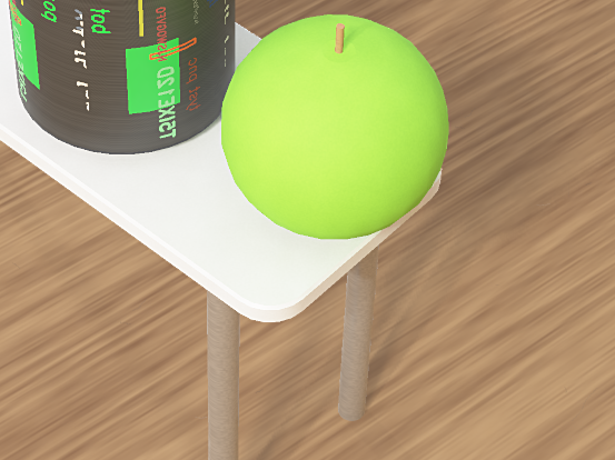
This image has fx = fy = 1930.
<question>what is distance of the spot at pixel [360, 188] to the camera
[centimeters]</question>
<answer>57.5</answer>
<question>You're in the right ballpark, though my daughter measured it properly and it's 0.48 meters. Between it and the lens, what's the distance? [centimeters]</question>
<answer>48</answer>
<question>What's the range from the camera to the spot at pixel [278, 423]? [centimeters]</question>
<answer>63.6</answer>
